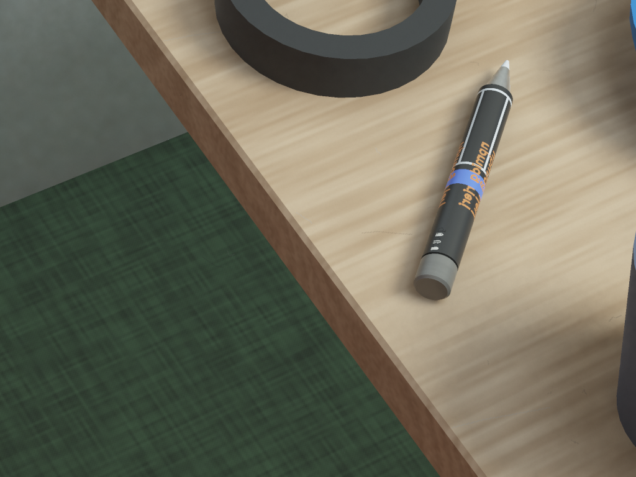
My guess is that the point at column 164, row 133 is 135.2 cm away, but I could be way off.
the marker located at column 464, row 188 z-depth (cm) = 87.7
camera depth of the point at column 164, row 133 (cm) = 167.9
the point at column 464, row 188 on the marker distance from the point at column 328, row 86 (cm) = 7.8
